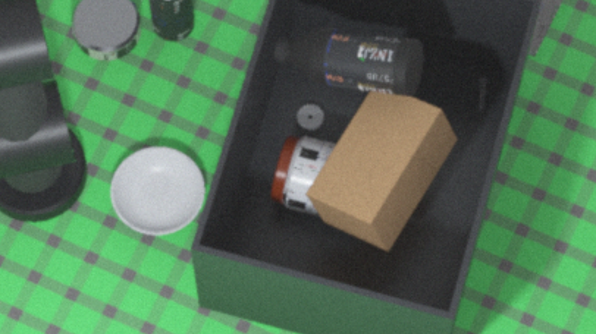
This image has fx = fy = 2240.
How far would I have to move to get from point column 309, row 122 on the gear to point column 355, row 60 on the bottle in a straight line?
Around 0.22 m, point to point.
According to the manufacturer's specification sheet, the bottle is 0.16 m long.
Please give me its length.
0.16 m end to end.
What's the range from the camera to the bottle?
Depth: 2.35 m.
